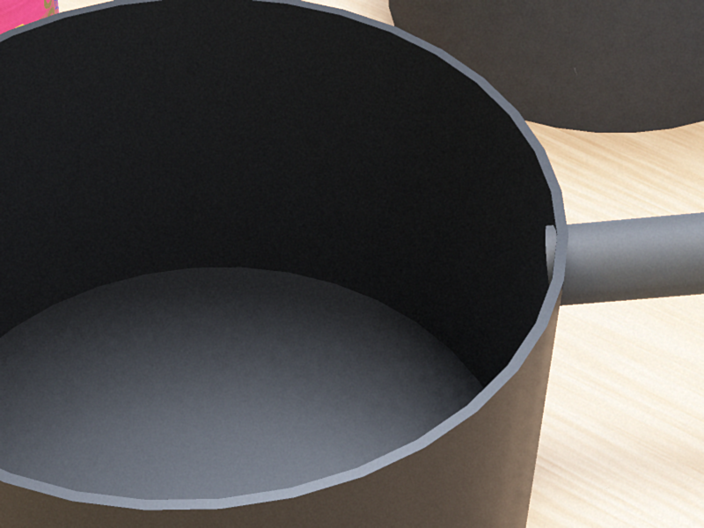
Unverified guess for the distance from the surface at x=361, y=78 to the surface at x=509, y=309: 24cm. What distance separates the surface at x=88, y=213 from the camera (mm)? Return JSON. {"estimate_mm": 659}
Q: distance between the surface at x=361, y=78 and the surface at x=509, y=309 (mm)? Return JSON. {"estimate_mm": 84}
